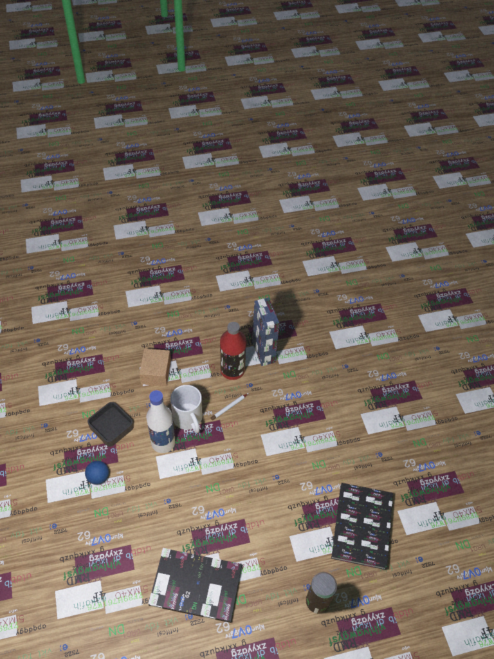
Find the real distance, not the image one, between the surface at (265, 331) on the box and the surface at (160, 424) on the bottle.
1.2ft.

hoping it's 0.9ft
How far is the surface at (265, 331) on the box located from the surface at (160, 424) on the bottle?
1.2ft.

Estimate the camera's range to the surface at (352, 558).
5.2ft.

